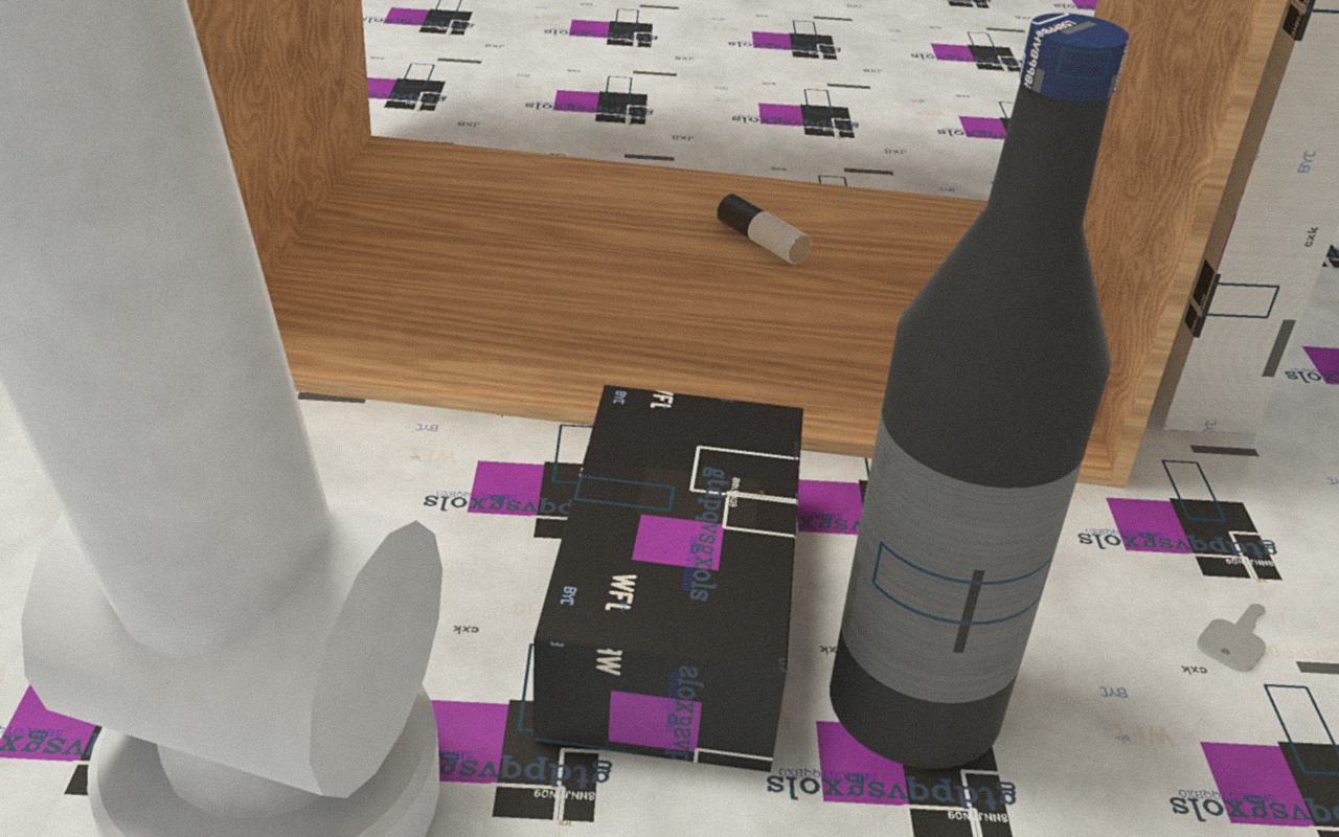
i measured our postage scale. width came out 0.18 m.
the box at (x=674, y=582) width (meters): 0.098
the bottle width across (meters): 0.073
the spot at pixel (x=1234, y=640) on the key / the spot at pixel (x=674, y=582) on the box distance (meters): 0.275
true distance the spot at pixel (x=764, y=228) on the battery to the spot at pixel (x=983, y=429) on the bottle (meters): 0.445
